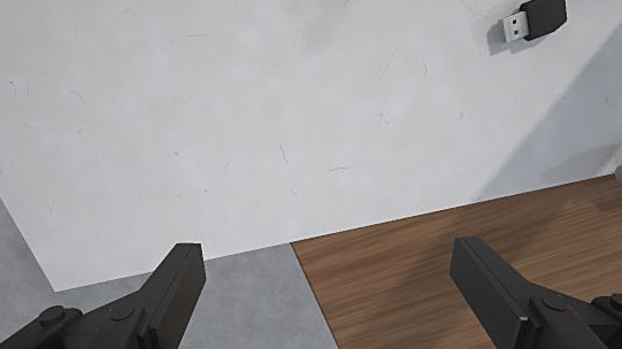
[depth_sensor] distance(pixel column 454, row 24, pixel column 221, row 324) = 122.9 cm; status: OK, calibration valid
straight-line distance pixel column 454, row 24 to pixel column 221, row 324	122.9 cm
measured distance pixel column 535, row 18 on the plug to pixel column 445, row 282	16.7 cm
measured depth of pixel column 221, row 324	116.9 cm
